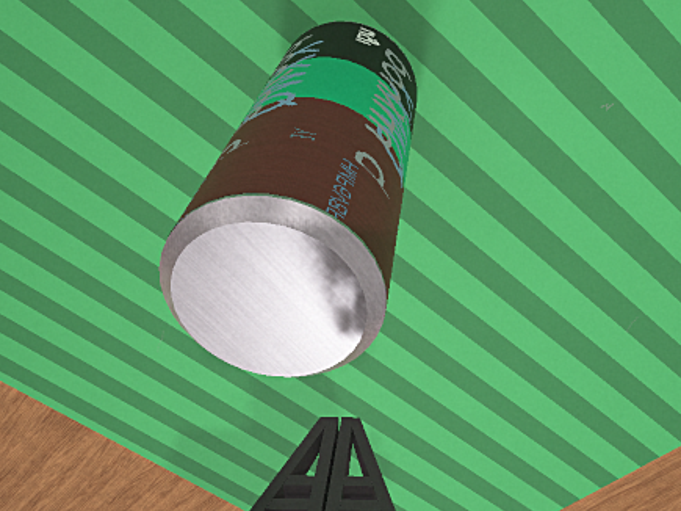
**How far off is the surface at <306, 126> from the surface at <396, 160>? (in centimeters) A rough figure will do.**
3cm

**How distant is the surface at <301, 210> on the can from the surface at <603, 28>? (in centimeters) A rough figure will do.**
16cm

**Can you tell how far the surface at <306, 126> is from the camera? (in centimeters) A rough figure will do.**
17cm

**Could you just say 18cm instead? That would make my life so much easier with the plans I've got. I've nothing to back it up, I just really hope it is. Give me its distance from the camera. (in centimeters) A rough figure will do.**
17cm

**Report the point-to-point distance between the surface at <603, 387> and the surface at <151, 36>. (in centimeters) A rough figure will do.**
26cm

